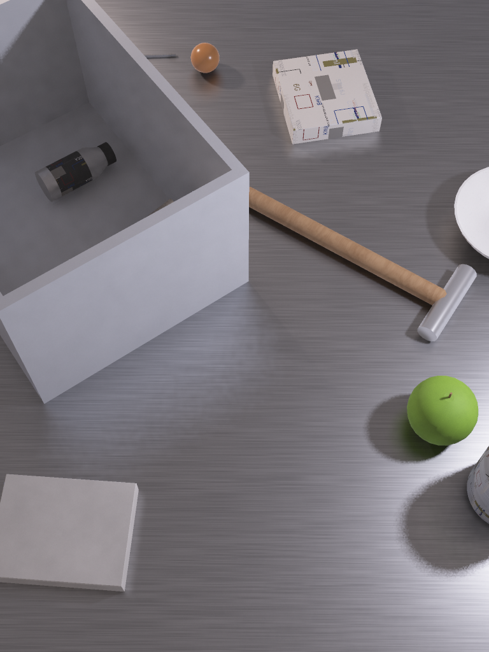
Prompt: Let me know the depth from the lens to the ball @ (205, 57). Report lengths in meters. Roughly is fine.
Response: The ball @ (205, 57) has a depth from the camera of 1.24 metres.

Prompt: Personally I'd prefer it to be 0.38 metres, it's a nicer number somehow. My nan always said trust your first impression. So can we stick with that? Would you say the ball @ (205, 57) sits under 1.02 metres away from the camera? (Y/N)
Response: N

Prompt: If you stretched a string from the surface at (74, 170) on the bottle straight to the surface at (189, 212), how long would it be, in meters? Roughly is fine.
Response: As the crow flies, the surface at (74, 170) on the bottle to the surface at (189, 212) is 0.31 metres.

